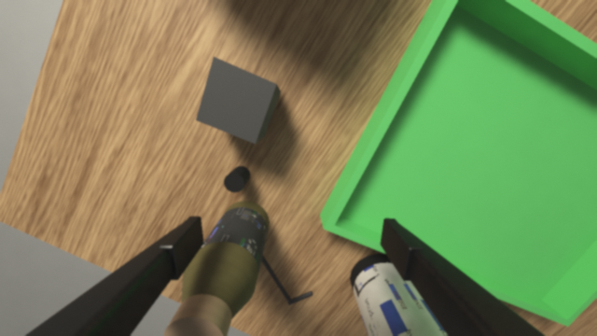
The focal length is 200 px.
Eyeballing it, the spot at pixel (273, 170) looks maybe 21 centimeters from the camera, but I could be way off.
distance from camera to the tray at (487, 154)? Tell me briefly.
Approximately 19.9 centimeters.
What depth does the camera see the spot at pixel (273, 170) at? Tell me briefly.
It's 20.1 centimeters away.
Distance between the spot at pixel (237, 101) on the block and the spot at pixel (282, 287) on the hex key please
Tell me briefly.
Looks like 20.5 centimeters.
